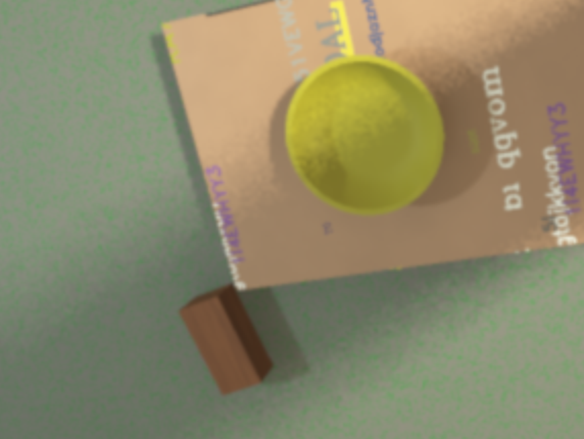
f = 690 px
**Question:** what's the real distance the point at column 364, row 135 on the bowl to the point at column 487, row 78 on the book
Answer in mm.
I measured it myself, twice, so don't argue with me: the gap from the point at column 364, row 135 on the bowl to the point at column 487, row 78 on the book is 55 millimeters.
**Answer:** 55 millimeters

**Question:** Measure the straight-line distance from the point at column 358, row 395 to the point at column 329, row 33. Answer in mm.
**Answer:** around 174 millimeters

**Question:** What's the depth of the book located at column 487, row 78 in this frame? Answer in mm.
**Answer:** around 265 millimeters

